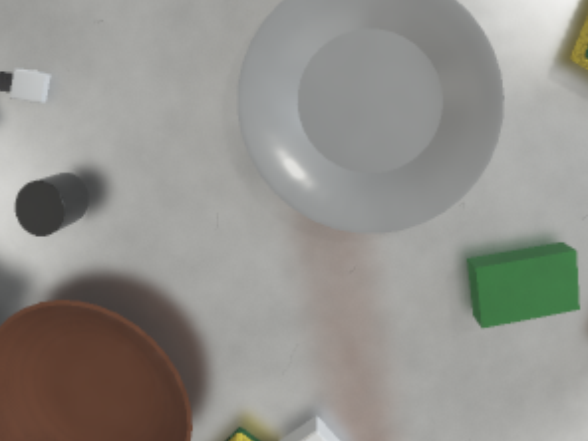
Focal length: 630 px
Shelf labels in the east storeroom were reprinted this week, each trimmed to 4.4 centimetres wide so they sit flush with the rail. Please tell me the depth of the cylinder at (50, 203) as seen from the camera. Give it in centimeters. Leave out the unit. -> 33.8
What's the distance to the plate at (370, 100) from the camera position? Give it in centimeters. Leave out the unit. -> 35.6
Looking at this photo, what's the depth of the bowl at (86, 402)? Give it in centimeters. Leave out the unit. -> 39.8
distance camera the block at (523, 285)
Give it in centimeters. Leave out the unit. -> 35.3
